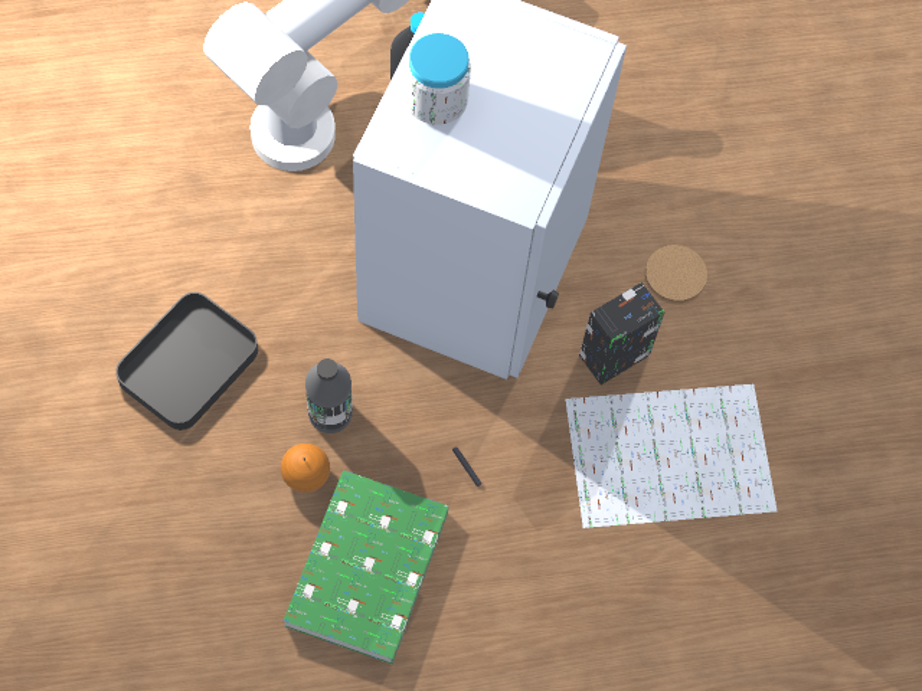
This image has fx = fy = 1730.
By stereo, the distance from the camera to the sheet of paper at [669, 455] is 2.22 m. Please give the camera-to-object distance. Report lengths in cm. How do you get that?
Distance = 222.0 cm (from the question)
So the depth is 222.0 cm.
